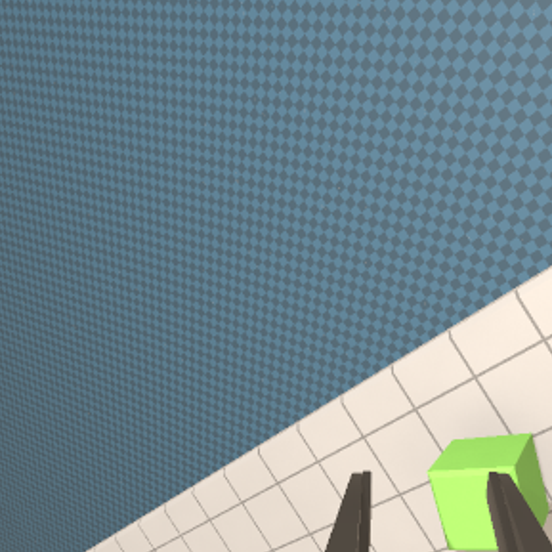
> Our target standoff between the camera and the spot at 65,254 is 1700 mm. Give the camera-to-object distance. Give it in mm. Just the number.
1772
